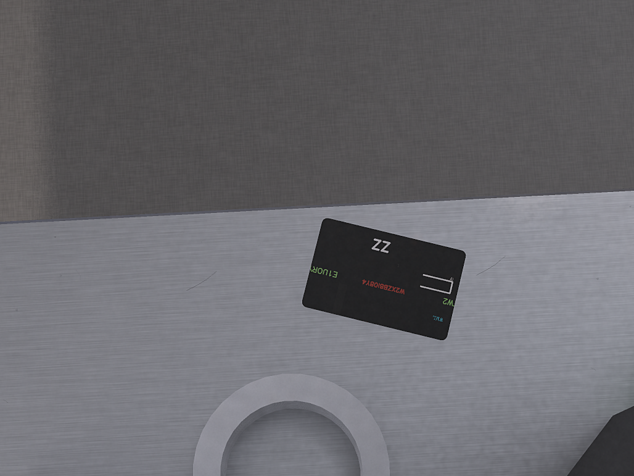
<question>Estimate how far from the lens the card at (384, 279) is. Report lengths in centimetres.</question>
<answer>I'd estimate 88.2 cm.</answer>
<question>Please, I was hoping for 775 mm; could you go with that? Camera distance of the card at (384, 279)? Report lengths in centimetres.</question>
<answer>Close to 88.2 cm.</answer>
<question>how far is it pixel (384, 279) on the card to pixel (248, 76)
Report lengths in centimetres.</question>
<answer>About 99.7 cm.</answer>
